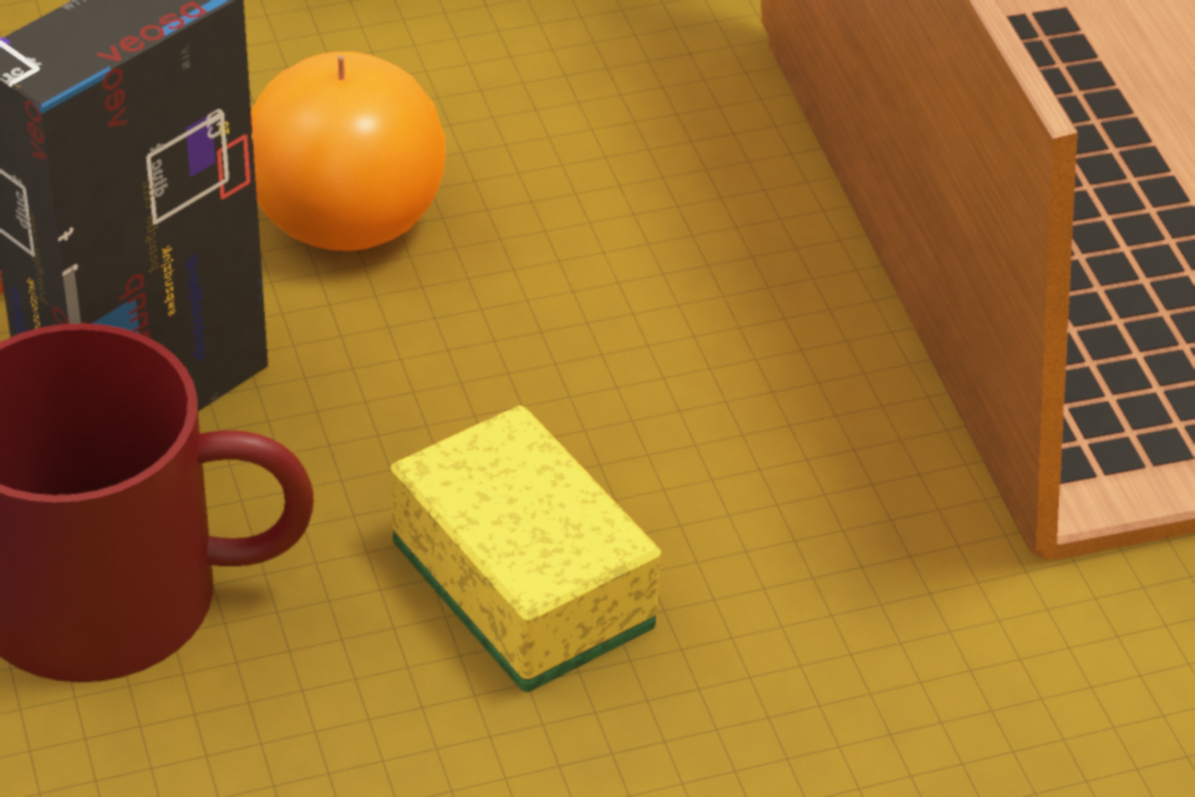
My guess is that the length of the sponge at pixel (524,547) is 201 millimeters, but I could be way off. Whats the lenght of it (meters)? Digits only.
0.094
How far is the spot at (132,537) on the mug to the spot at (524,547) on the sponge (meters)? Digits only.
0.131
